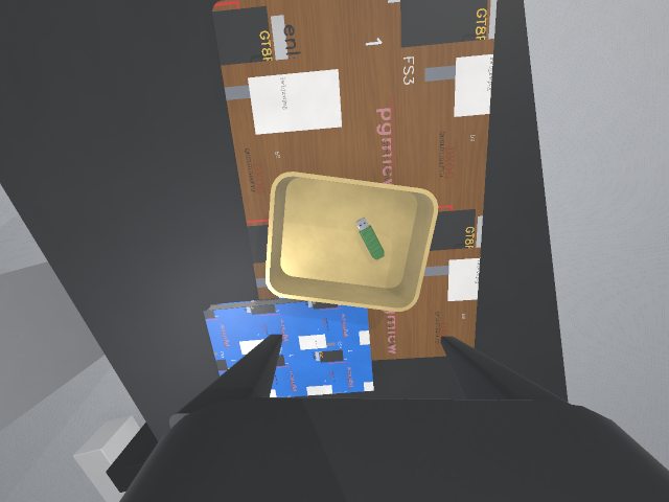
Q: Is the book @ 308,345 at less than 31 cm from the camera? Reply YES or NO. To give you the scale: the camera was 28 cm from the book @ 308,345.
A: YES
